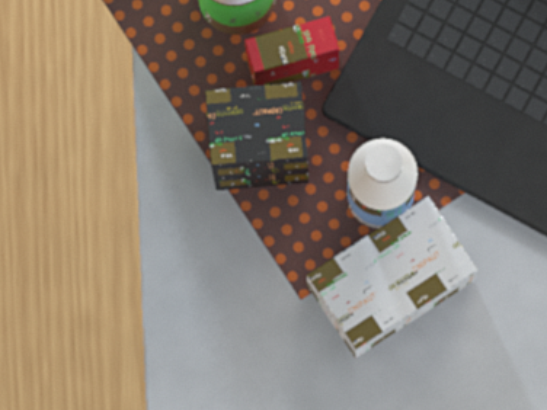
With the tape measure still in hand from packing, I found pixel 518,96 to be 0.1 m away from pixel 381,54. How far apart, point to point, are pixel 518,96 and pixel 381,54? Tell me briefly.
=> Straight line: 0.1 m.
